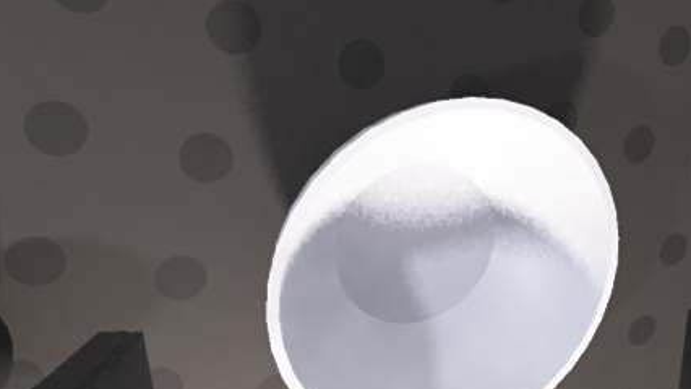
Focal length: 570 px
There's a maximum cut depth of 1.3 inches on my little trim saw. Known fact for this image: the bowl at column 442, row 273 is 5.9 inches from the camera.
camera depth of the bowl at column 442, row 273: 5.9 inches
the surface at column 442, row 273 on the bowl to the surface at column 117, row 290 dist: 3 inches
